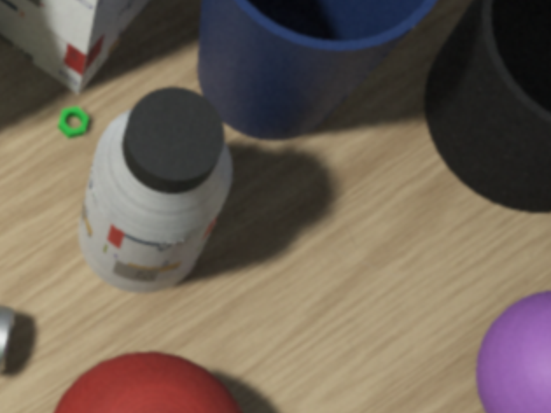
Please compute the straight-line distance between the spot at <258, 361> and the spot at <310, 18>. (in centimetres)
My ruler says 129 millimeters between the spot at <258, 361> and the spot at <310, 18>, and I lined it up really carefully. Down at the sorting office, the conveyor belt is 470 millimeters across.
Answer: Straight line: 12.9 centimeters.
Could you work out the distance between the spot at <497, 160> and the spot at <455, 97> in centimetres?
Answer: Straight line: 2.6 centimeters.
